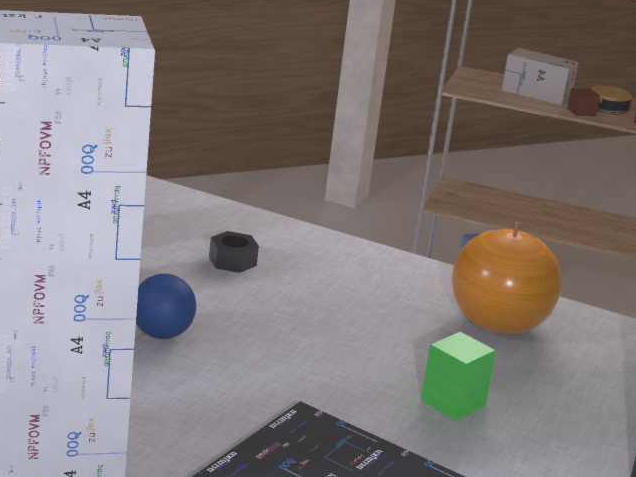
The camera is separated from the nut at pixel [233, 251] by 98 cm.
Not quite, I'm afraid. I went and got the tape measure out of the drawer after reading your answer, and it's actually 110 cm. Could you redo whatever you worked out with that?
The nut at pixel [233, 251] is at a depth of 110 cm.
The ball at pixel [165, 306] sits 97 cm from the camera.
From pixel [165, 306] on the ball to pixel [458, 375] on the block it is 21 cm.
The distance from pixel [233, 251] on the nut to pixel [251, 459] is 28 cm.
